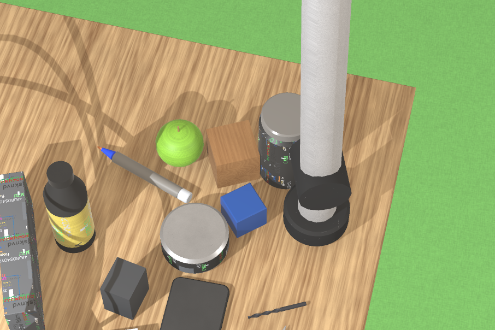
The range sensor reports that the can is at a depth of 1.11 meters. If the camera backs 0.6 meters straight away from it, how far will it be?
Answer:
1.71 meters.
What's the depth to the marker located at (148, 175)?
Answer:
Around 1.16 meters.
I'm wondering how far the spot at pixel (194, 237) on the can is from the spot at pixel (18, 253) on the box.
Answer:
Around 0.16 meters.
